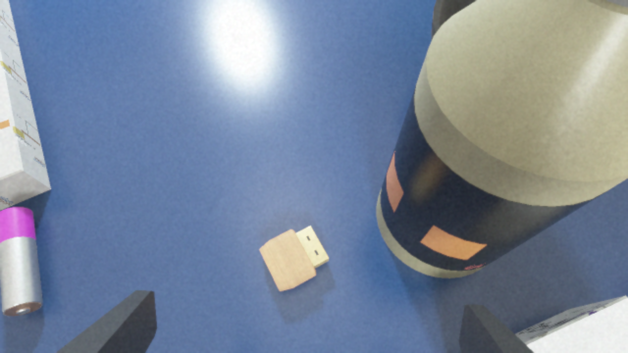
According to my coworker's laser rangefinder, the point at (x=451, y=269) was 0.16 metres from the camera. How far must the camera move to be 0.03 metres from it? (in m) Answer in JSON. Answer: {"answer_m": 0.13}
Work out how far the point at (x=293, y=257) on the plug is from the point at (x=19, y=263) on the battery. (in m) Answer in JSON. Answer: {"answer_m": 0.125}
